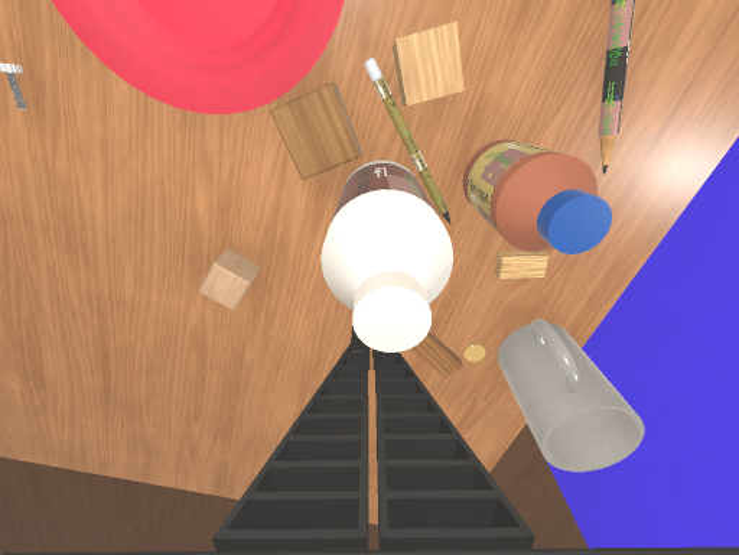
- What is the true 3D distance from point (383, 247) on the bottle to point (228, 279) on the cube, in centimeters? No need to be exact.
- 18 cm
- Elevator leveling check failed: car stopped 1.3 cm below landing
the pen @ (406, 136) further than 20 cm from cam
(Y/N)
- Y
